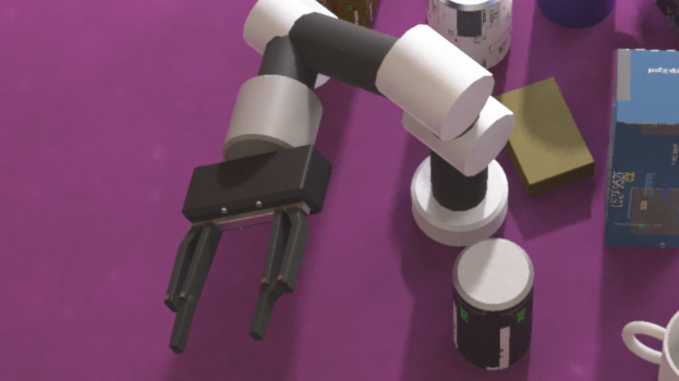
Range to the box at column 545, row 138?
2.31m
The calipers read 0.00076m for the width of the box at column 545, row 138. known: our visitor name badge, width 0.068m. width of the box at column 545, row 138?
Roughly 0.06m. The 0.00076m figure must have the wrong number or unit.
